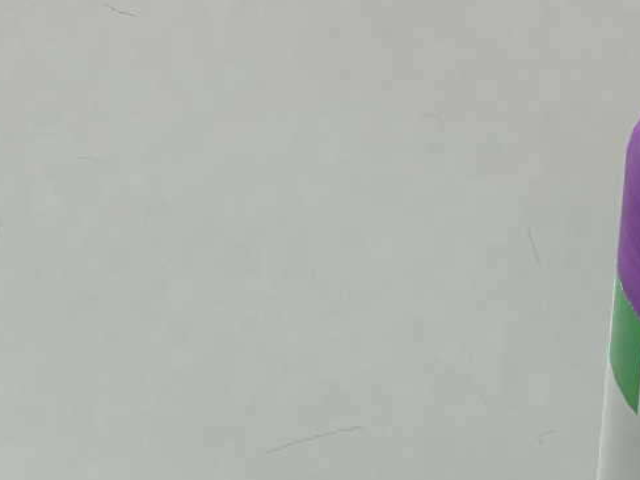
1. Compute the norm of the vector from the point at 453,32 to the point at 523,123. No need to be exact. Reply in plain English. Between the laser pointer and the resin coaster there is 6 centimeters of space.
The direct distance between the point at 453,32 and the point at 523,123 works out to 5 centimeters.
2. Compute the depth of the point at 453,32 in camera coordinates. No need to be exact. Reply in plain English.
Measured from the camera, the point at 453,32 is 62 centimeters away.
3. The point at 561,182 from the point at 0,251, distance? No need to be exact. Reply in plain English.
The distance from the point at 561,182 to the point at 0,251 is 14 centimeters.
